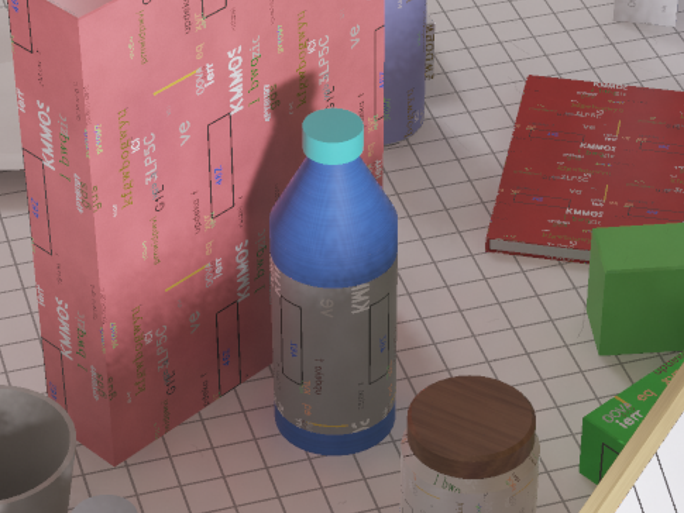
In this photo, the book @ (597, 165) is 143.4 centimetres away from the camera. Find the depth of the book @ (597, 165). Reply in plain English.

143.4 centimetres from the camera.

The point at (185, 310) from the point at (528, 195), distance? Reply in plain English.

It comes to 26.5 centimetres.

